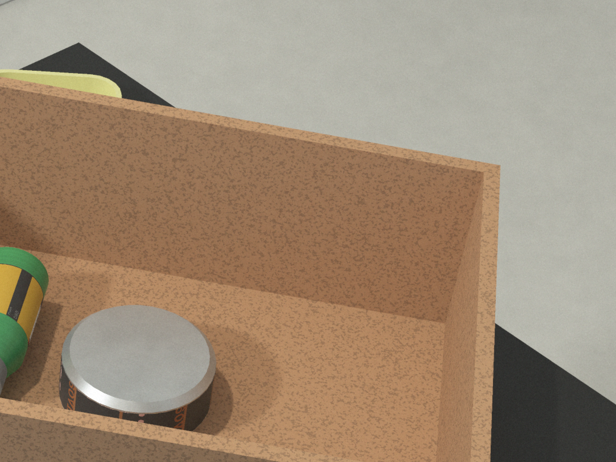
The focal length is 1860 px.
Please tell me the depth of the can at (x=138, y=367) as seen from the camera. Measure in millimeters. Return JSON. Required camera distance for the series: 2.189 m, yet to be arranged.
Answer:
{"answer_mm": 1010}
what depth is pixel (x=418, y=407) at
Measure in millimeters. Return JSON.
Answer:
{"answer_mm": 1068}
